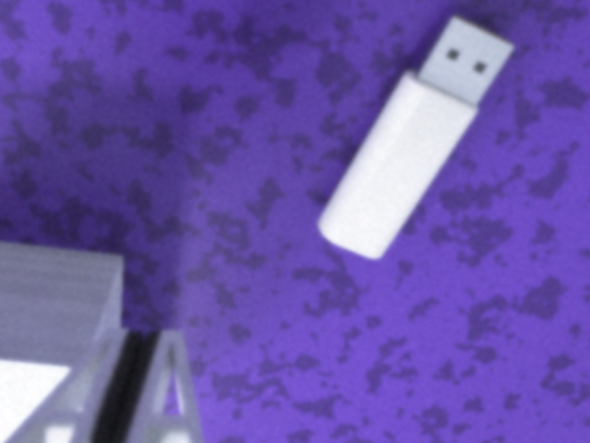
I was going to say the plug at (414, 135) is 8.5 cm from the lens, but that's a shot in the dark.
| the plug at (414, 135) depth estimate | 11.4 cm. |
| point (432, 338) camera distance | 15.1 cm. |
